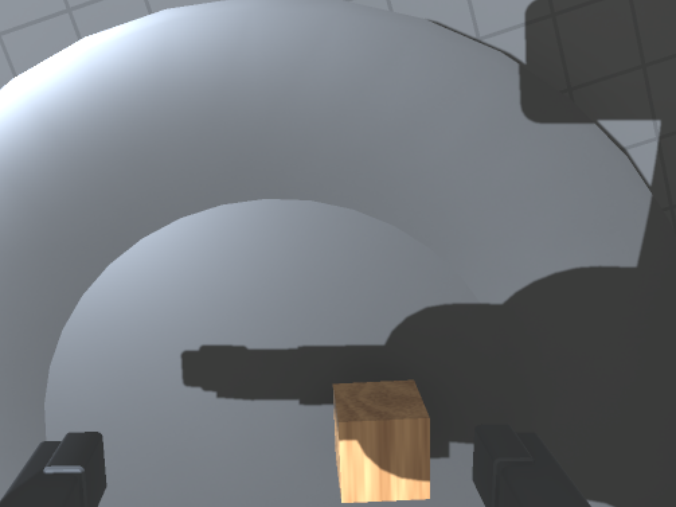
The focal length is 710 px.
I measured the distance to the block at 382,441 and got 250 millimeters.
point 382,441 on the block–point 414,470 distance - 16 millimeters
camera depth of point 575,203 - 255 millimeters
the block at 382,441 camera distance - 250 millimeters
